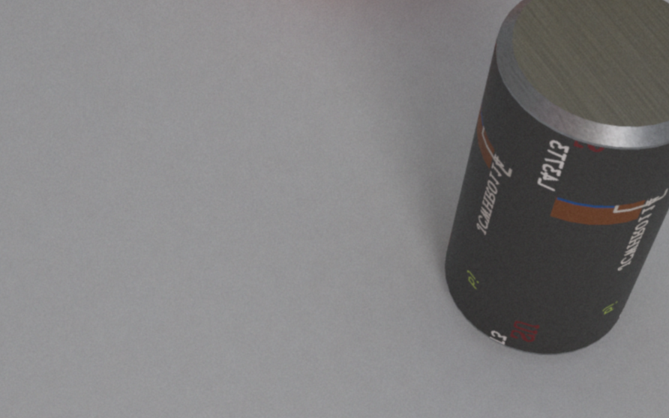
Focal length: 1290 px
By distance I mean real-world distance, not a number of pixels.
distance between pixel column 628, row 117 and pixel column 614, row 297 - 9 centimetres
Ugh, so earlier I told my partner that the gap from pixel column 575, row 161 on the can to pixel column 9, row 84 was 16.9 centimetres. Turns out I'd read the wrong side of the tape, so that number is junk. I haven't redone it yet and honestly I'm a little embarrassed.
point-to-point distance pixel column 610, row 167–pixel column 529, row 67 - 3.6 centimetres
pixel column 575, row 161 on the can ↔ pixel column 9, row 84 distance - 24.8 centimetres
